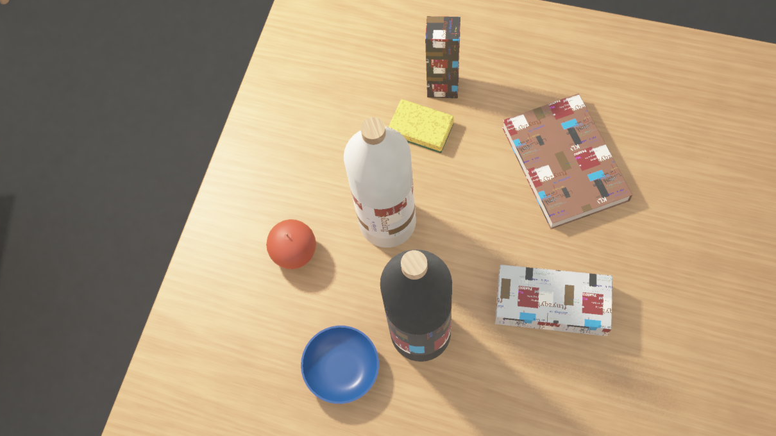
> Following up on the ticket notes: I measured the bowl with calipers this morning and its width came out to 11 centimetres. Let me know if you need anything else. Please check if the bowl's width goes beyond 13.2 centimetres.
No.
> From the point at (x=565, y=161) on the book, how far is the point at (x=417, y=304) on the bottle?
42.5 centimetres.
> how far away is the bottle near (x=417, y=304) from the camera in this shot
105.1 centimetres.
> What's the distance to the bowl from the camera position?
128.3 centimetres.
